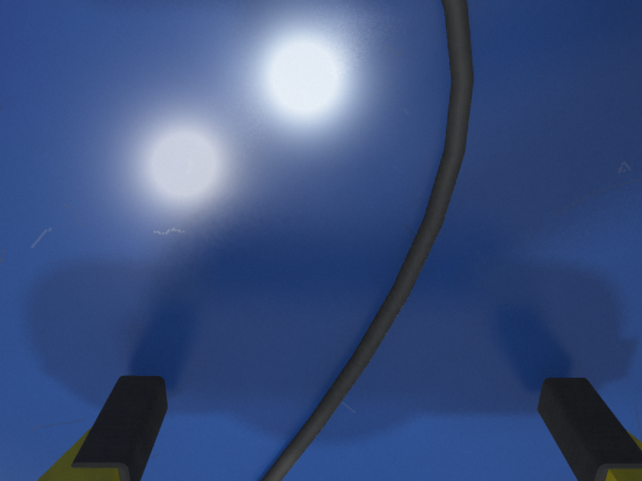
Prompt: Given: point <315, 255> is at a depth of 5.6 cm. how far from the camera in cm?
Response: 5.6 cm.

